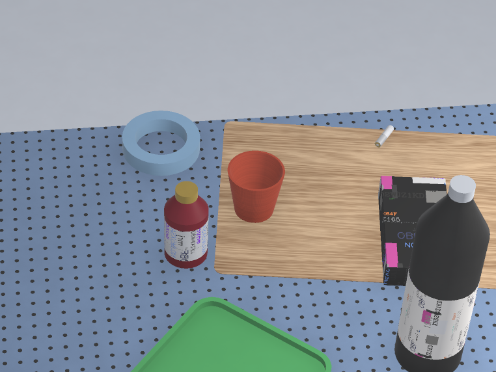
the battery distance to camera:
2.18 m.
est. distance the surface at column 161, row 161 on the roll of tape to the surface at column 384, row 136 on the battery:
0.34 m.
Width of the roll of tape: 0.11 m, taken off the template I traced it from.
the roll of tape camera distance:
2.08 m.
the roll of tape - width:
0.11 m.
